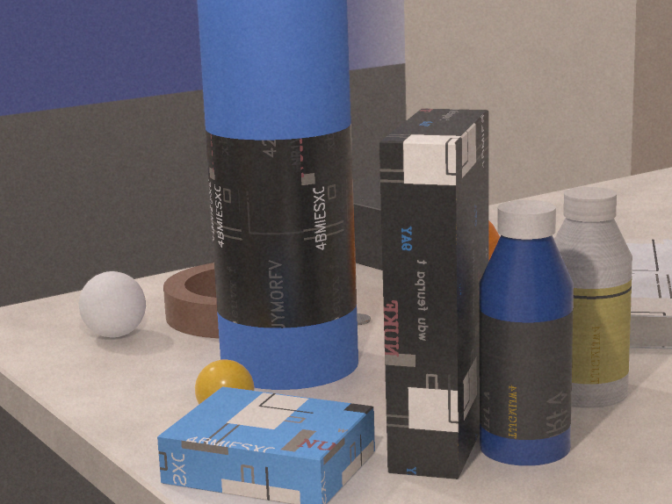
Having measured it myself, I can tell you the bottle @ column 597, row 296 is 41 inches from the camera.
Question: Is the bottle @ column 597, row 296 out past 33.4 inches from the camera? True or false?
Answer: True.

